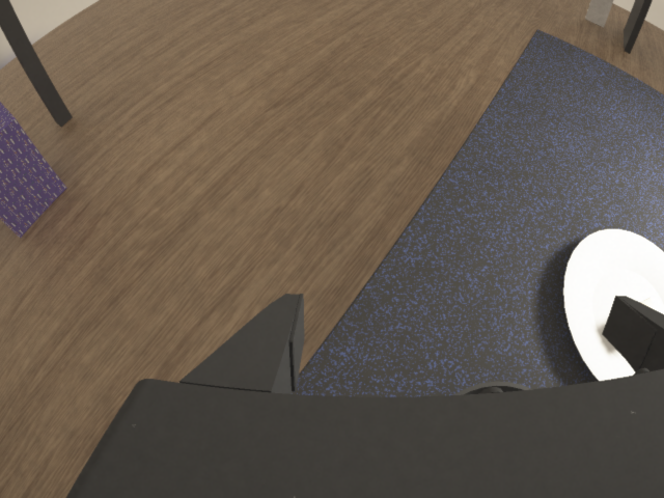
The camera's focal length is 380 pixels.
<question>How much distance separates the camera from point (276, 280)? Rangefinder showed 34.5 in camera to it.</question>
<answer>The depth is 34.5 in.</answer>
